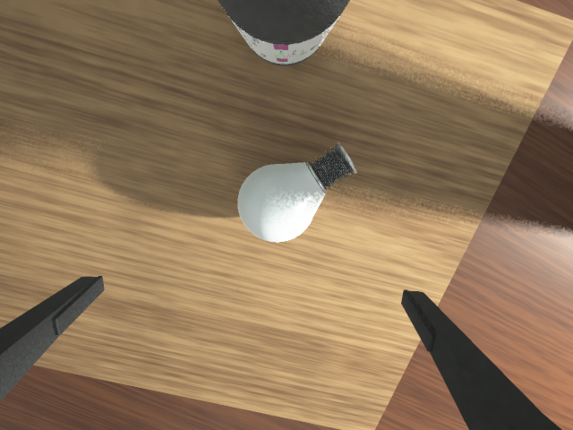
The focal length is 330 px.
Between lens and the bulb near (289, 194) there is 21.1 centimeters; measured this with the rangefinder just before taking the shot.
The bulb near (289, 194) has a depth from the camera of 21.1 centimeters.
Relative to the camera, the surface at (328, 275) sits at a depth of 28.7 centimeters.
